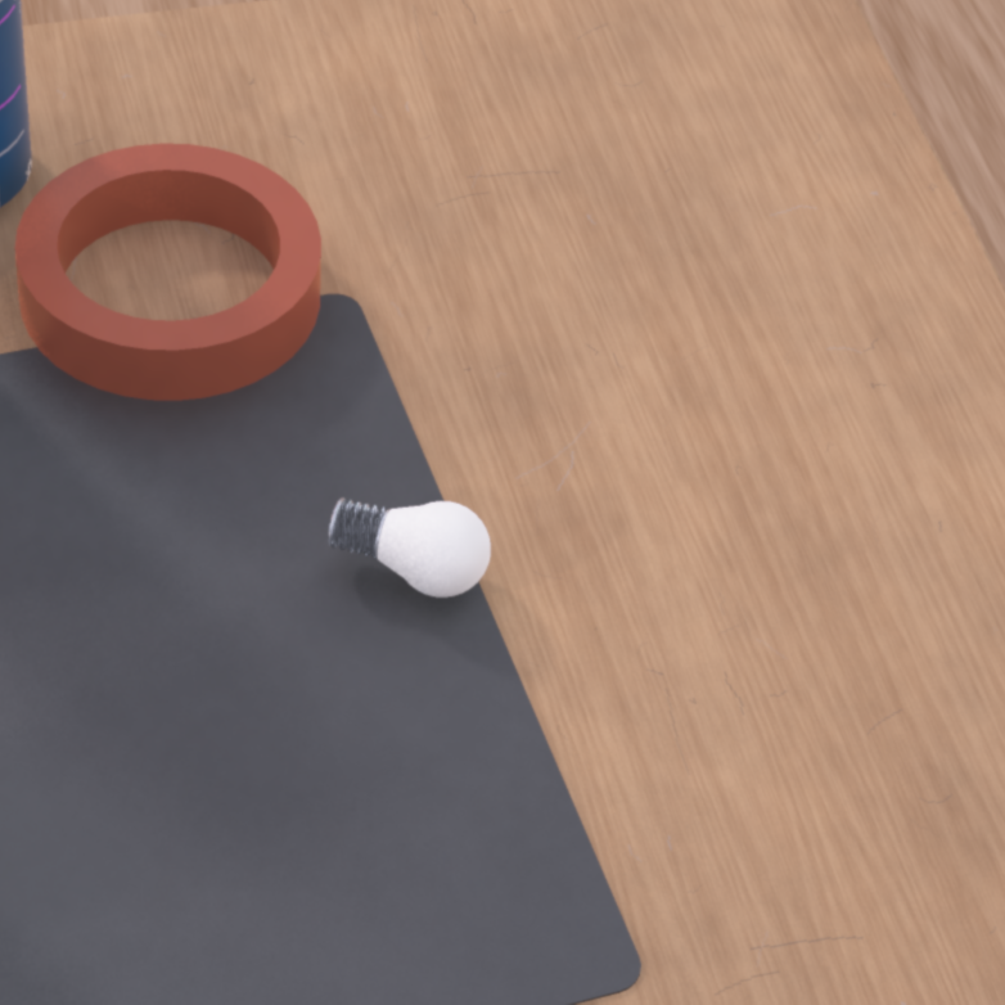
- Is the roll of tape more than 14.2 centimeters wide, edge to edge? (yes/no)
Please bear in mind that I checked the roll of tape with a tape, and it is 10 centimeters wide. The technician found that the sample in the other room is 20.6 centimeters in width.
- No.
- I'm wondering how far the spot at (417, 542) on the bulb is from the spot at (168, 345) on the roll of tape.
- 11.8 centimeters.
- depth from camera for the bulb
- 97.5 centimeters.
